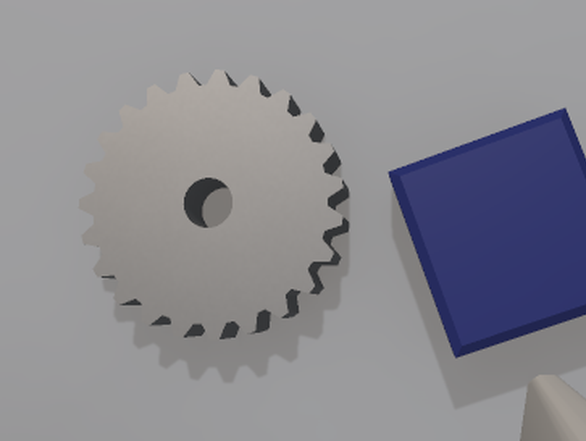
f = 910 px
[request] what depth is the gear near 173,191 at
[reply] 0.131 m.
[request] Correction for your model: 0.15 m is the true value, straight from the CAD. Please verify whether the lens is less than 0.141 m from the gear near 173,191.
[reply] No.
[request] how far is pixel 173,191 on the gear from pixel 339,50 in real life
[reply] 0.039 m.
